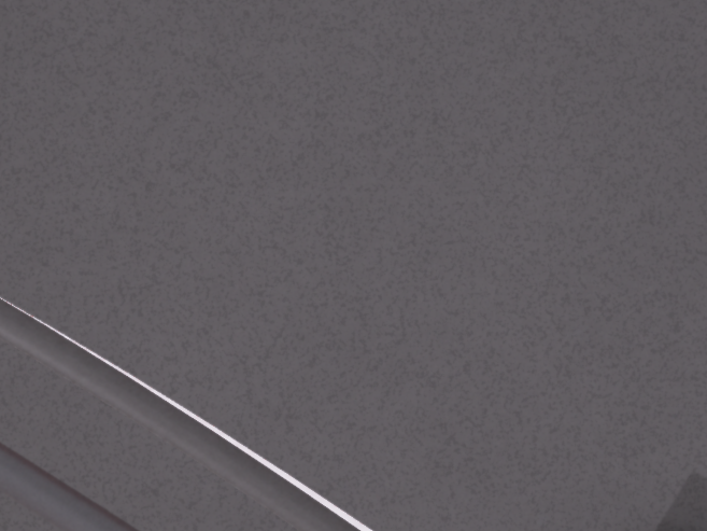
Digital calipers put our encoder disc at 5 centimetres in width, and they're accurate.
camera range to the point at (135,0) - 42 centimetres
